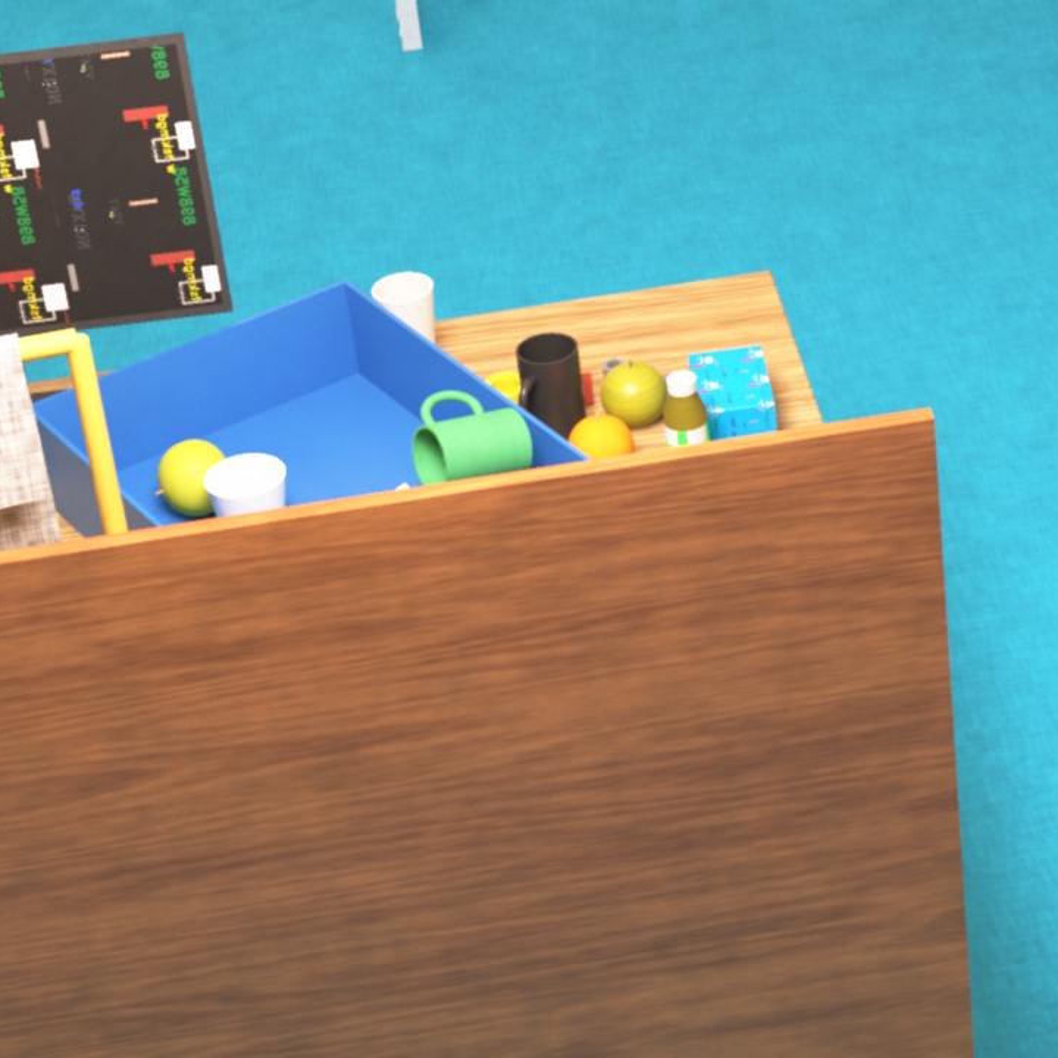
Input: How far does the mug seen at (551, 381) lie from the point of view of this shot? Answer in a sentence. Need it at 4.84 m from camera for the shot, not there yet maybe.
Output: Its depth is about 3.98 m.
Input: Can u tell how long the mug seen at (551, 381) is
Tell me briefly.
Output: around 0.11 m
